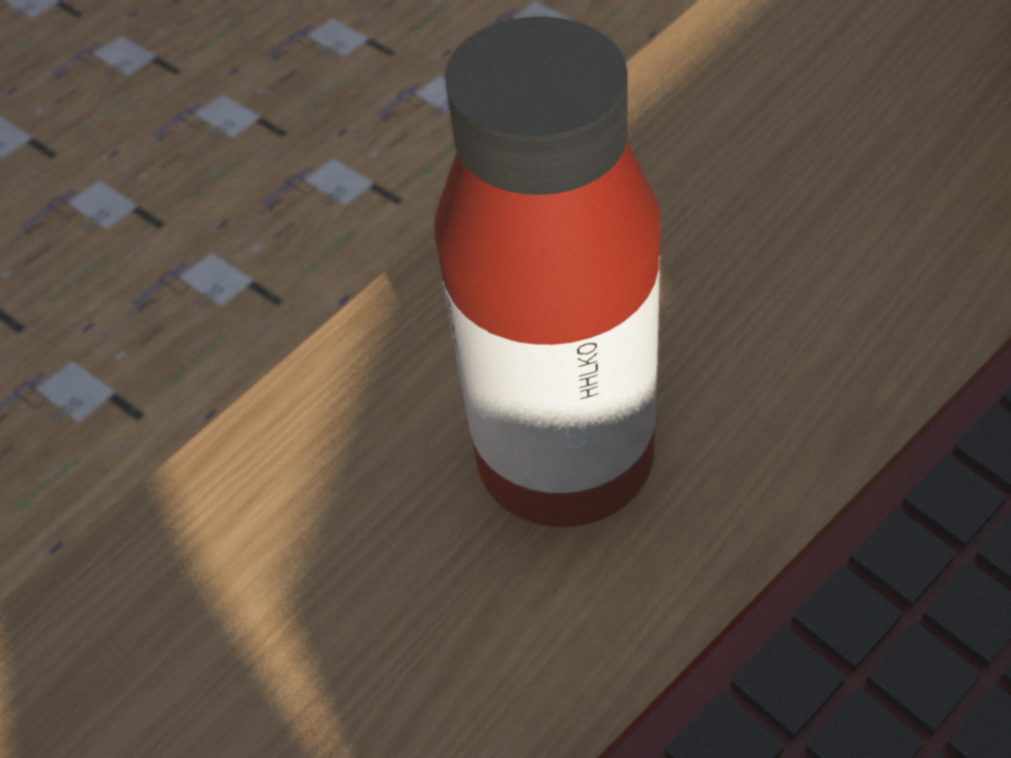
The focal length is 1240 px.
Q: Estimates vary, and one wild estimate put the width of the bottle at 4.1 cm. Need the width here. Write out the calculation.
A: Depth ≈ 22.8 cm
Opposite edges: (441, 271), (659, 271)
Apparent size = 659 − 441 = 218 px
True size = depth × apparent size ÷ focal length = 22.8 × 218 ÷ 1240 = 4.0 cm
